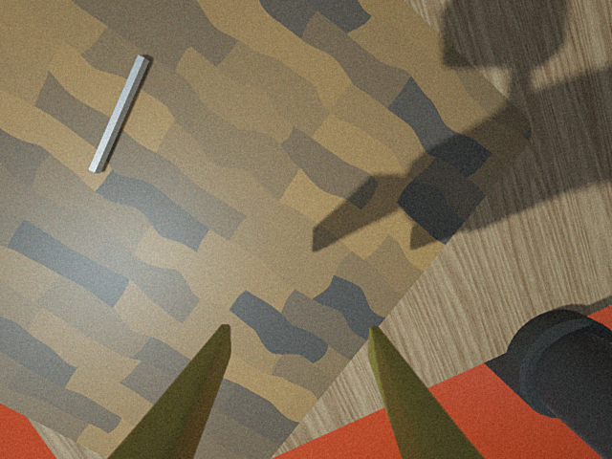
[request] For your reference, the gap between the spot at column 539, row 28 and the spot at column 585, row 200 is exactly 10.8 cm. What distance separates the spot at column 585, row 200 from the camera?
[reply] Depth: 21 cm.
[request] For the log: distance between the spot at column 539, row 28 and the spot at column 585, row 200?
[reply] I get 10.8 cm.
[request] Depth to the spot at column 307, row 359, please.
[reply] The depth is 21.3 cm.
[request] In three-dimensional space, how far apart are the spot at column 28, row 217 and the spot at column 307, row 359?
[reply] I get 18.2 cm.
